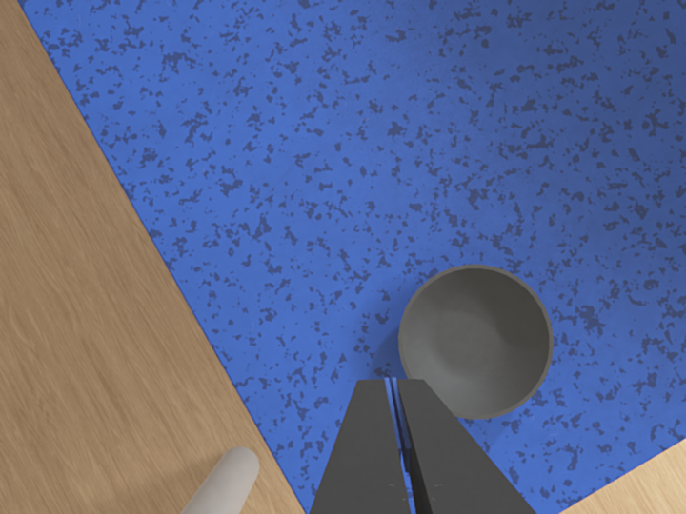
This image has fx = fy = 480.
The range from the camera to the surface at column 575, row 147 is 38cm.
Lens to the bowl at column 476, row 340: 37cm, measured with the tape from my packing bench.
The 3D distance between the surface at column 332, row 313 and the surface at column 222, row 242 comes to 10cm.
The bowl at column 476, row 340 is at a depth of 37cm.
